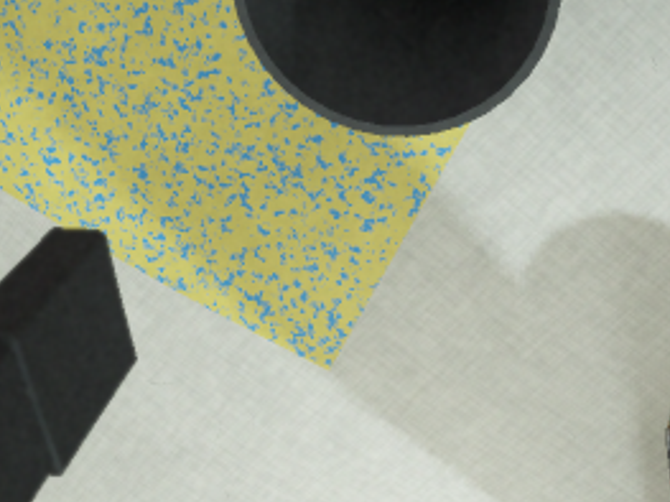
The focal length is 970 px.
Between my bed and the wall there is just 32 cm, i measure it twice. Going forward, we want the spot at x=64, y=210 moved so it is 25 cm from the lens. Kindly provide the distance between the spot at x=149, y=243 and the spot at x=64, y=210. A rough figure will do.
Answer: 4 cm
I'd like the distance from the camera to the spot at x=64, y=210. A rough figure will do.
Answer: 42 cm
